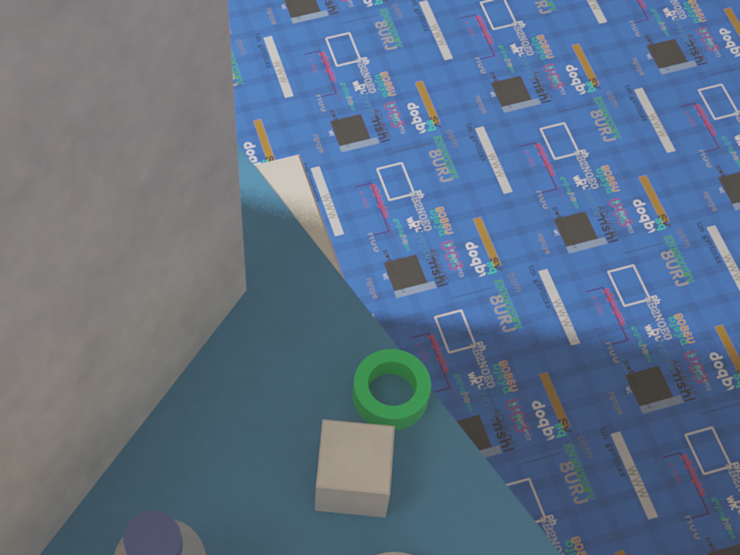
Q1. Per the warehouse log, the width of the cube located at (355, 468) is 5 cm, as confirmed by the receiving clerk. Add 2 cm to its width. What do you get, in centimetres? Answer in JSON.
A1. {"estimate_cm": 7}

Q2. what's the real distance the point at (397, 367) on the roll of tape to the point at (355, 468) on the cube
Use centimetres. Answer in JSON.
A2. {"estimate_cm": 11}

